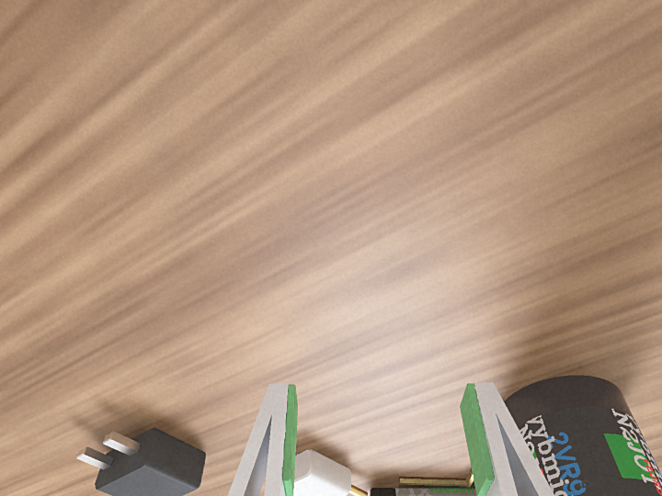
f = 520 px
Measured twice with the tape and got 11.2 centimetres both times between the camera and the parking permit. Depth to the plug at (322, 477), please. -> 25.5 centimetres
